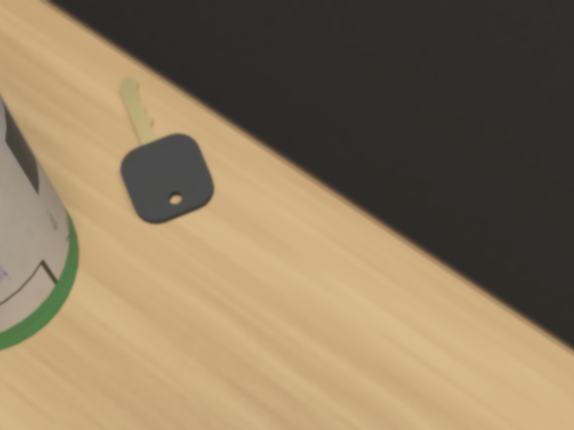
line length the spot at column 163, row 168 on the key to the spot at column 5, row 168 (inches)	3.6
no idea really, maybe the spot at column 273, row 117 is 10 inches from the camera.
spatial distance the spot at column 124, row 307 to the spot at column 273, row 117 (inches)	22.6
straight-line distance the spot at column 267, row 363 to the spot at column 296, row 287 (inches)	1
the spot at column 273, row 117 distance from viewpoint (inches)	37.8
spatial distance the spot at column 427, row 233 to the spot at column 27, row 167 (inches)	24.9
